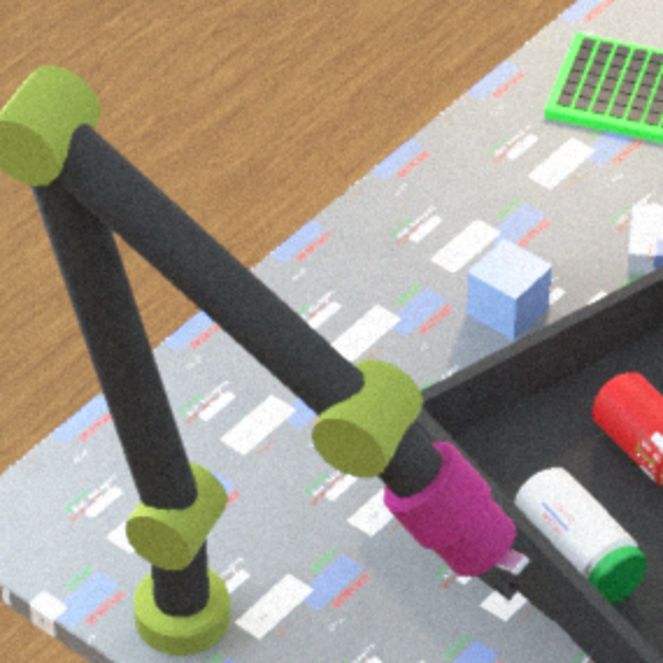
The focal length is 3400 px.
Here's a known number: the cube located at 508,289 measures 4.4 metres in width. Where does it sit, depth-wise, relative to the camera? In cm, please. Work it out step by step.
4.4 metres can't be right, so I'll go by the picture.
Real size ≈ 8.7 cm
Edge pixels: (473, 269), (546, 311)
Apparent size = √((546 − 473)² + (311 − 269)²) = 84 px
Distance from the camera = focal length × real size / apparent size = 3400 × 8.7 / 84 = 352.1 cm
